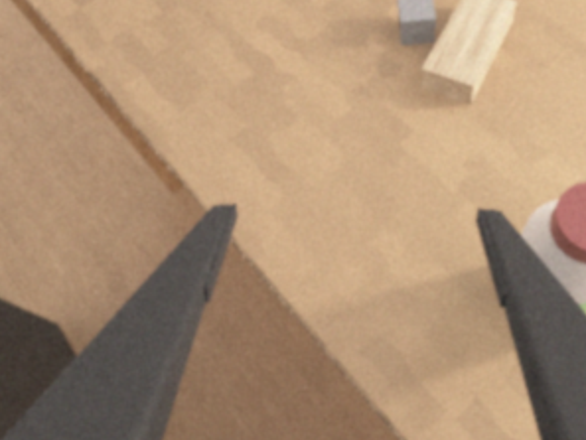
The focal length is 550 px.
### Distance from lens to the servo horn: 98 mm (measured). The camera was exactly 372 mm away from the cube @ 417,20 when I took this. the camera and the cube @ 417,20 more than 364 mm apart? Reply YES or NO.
YES

